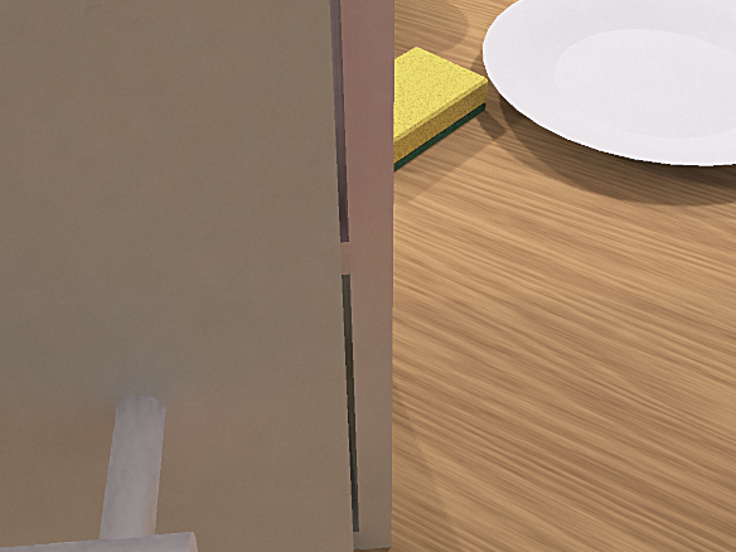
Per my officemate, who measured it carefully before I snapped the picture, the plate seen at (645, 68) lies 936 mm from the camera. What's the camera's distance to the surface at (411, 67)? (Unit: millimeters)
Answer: 888 mm.
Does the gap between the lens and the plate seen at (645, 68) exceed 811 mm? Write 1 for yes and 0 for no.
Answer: 1
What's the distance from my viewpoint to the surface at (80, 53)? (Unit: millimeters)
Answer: 150 mm from the camera.
